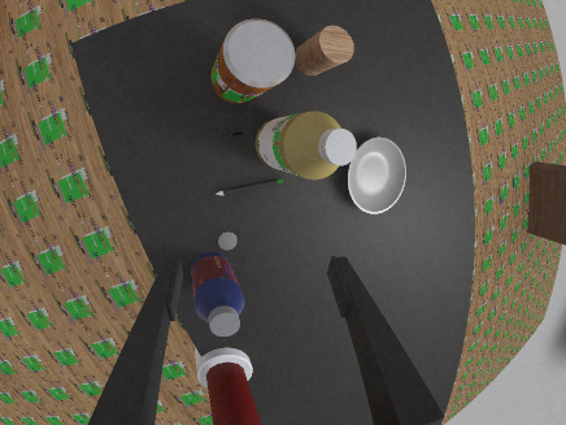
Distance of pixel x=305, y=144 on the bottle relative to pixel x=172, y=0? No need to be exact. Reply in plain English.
About 117 cm, straight-line.
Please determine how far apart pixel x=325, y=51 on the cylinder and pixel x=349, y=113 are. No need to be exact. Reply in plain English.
They're about 13 cm apart.
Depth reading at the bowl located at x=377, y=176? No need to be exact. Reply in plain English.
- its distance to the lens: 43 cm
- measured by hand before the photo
It's 43 cm.
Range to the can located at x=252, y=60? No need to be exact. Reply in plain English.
Depth: 22 cm.
